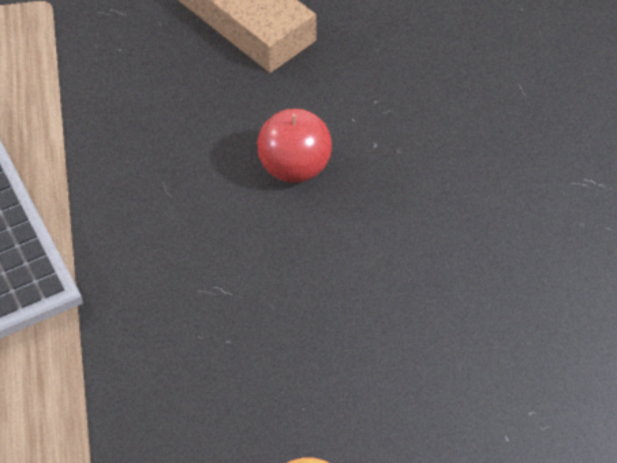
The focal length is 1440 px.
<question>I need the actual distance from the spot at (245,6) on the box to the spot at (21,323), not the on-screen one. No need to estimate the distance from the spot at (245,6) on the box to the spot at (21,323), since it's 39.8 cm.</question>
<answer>39.8 cm</answer>
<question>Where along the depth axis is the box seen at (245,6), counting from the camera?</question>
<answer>142 cm</answer>
